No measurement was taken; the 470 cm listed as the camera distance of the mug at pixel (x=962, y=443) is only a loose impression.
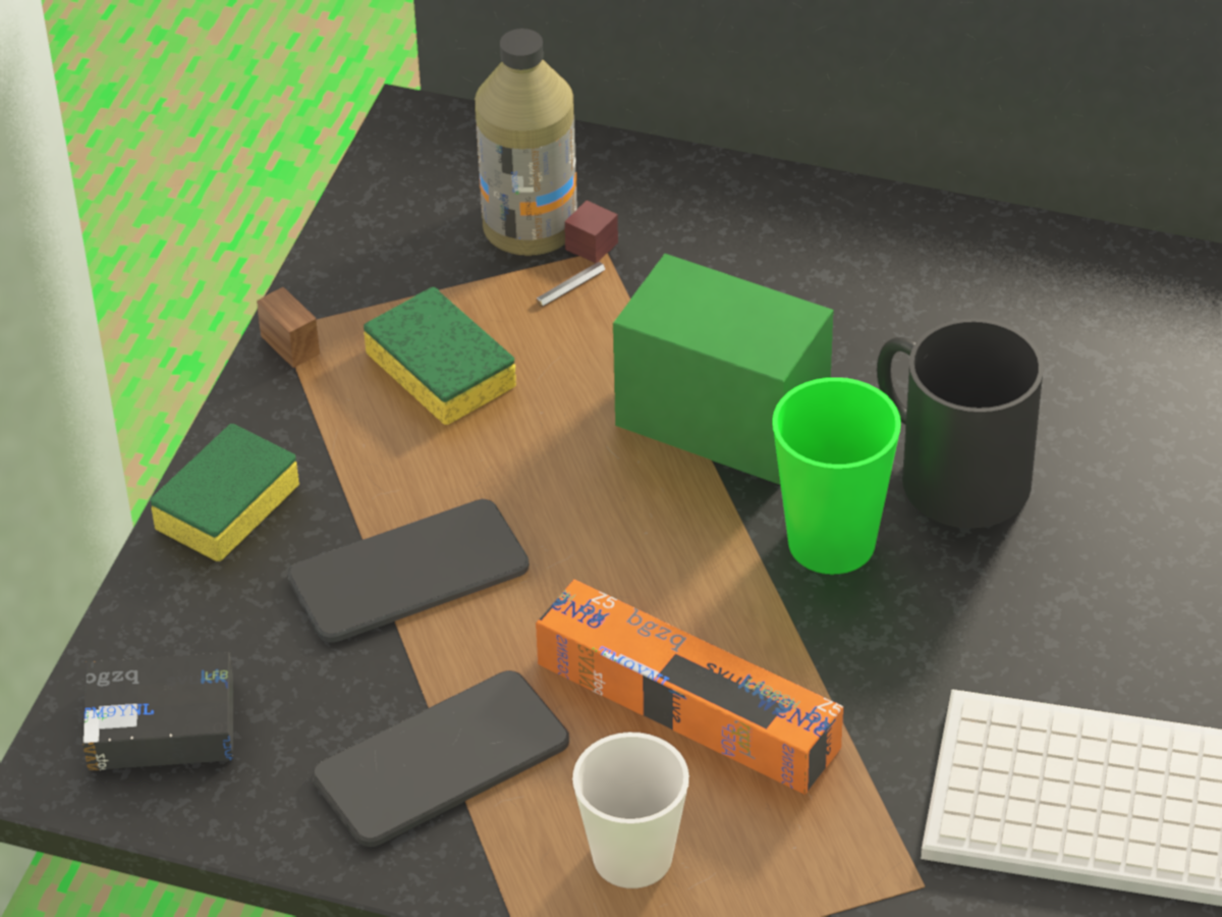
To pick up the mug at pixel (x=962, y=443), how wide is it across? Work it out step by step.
Distance ≈ 224.7 cm
Edge pixels: (904, 439), (1038, 406)
Apparent span = √((1038 − 904)² + (439 − 406)²) = 138 px
Focal length ≈ 3400 px
Actual span = distance × apparent span / focal length = 224.7 × 138 / 3400 = 9.1 cm
